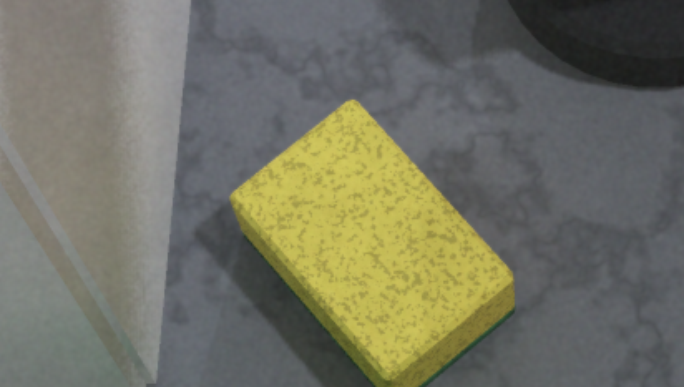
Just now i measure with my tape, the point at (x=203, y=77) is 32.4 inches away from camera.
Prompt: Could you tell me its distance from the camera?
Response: 32.4 inches

